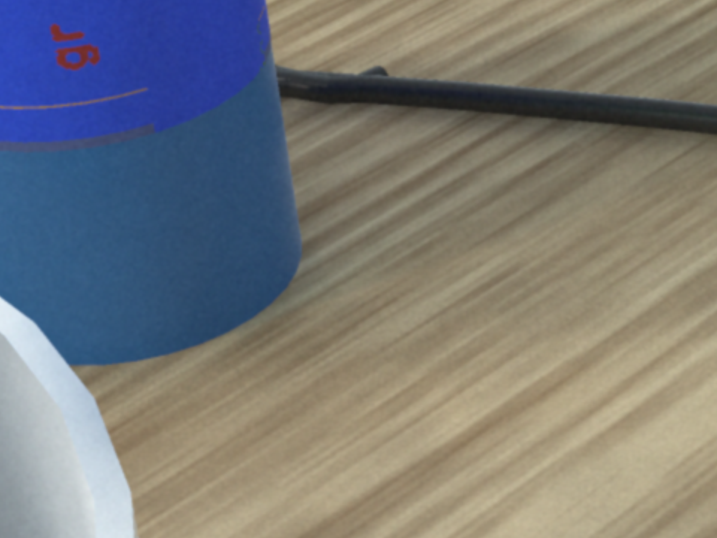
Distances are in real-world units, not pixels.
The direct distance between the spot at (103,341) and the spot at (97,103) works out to 43 mm.
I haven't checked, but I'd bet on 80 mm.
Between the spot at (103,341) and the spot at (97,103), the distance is 43 mm.
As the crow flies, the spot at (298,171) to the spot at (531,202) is 46 mm.
